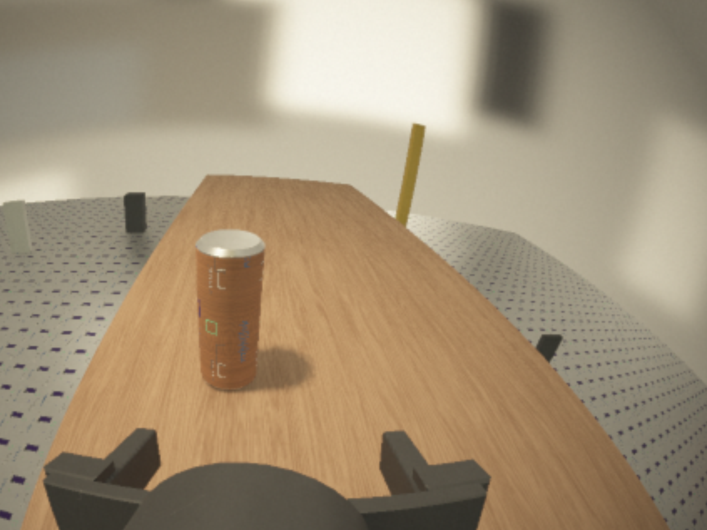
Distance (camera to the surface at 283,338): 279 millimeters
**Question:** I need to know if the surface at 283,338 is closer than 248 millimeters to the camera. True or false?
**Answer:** false

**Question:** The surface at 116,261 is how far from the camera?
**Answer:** 1633 millimeters

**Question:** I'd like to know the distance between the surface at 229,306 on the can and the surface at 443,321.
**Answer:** 245 millimeters

